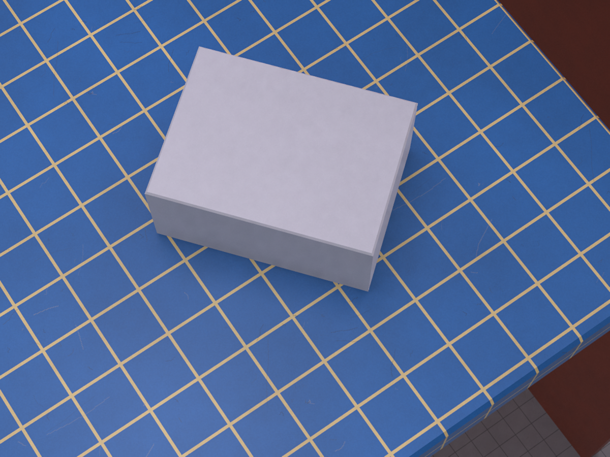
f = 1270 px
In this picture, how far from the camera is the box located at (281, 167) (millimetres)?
505
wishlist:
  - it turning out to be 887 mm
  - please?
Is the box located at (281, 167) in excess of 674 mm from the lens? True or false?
false
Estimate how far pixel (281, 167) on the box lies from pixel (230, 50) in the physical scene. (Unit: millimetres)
94
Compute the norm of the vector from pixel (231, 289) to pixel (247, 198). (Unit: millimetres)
51
